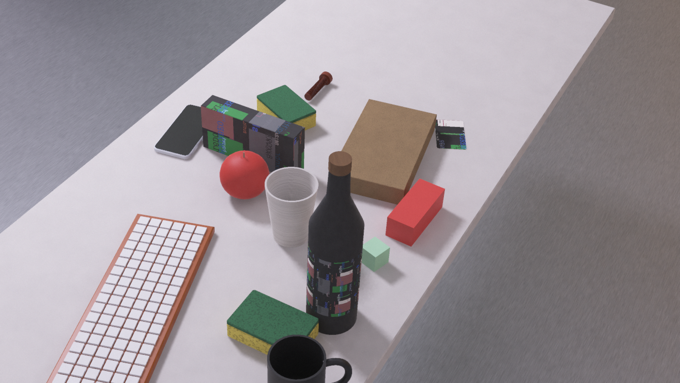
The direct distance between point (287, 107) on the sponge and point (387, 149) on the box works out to 0.21 metres.
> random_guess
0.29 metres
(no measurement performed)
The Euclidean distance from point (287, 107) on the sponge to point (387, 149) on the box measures 0.21 metres.
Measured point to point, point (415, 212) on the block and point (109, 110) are 1.64 metres apart.
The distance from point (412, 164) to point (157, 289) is 0.49 metres.
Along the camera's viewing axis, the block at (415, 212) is 1.52 metres out.
